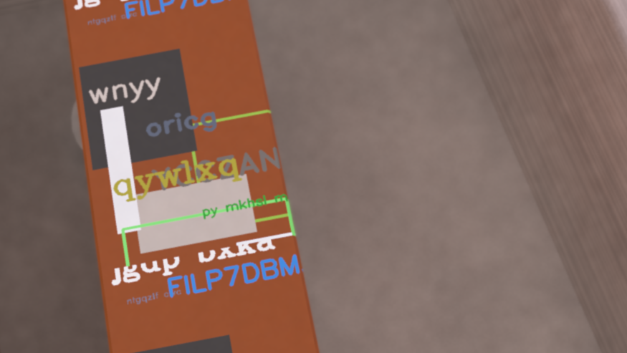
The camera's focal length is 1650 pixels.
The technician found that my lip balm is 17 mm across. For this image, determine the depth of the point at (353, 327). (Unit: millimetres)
678 mm
